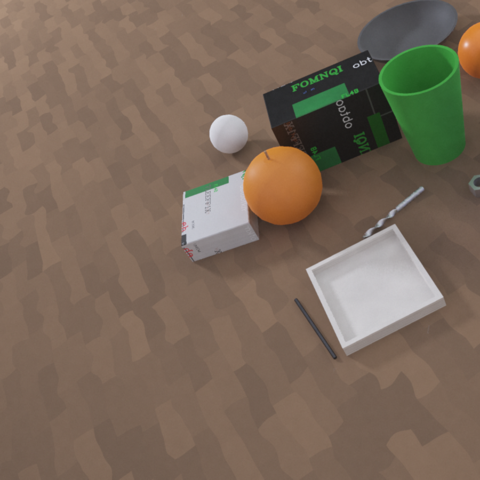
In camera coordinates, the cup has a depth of 61.1 cm.
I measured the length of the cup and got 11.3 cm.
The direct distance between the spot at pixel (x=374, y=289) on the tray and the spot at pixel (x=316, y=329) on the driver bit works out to 6.2 cm.
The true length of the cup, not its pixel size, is 11.3 cm.
